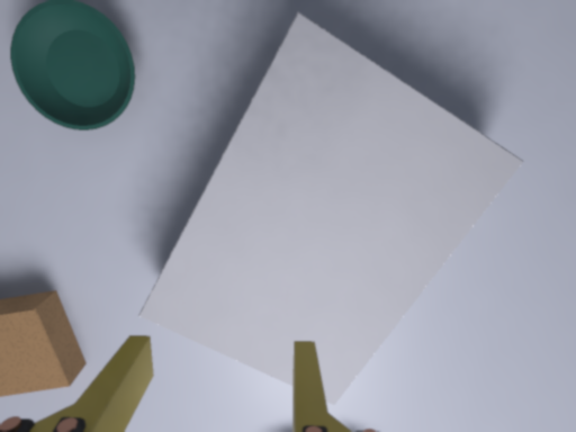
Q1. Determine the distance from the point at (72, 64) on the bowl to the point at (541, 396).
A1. 48.5 centimetres

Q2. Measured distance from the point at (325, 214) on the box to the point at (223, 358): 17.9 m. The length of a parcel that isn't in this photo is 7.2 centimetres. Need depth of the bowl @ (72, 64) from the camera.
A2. 24.6 centimetres

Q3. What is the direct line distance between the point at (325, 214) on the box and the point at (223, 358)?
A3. I think there's been a mix-up: it looks like 17.9 centimetres, not 17.9 m.

